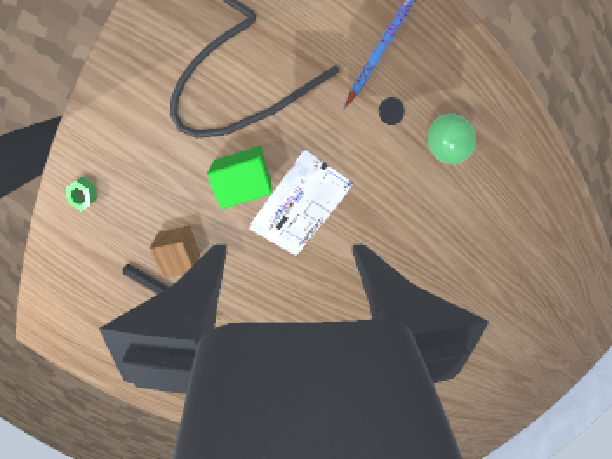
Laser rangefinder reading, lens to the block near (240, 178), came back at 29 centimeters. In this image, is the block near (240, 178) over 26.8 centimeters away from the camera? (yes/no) yes
